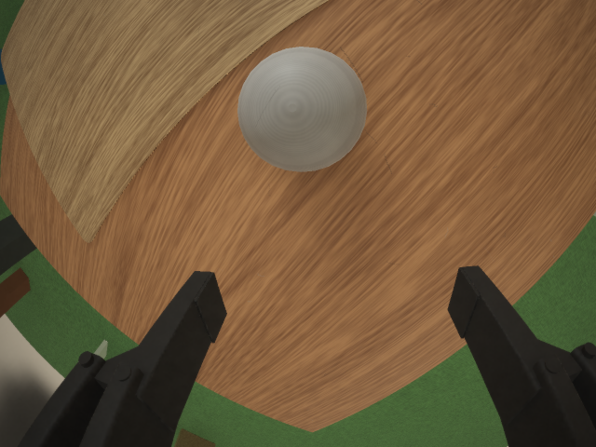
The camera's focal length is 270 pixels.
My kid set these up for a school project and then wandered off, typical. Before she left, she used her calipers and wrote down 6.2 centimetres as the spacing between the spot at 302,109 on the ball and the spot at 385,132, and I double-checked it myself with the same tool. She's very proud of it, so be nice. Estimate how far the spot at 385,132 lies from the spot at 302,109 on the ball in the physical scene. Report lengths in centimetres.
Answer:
I get 6.2 centimetres.
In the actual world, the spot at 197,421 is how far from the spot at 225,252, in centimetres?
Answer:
192.5 centimetres
